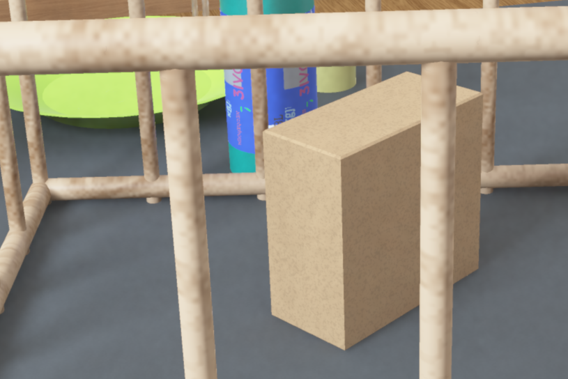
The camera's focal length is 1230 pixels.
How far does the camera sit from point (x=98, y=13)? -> 394 centimeters.
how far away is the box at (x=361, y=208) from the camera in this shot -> 43.7 centimeters.
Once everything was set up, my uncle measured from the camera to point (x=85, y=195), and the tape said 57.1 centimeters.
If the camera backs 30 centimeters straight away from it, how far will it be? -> 87.1 centimeters.
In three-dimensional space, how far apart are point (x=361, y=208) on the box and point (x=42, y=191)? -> 18.7 centimeters.
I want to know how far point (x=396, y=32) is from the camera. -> 23.3 centimeters.
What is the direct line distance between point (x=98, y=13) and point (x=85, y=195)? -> 345.1 centimeters.
